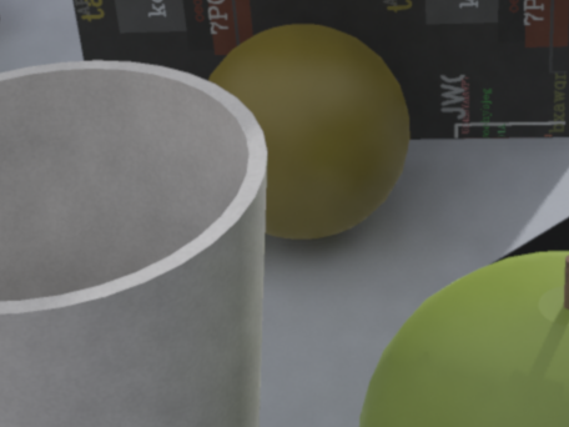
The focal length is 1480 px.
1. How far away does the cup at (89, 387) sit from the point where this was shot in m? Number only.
0.23
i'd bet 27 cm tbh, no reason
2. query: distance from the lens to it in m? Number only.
0.23
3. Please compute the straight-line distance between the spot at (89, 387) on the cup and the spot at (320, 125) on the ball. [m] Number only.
0.148
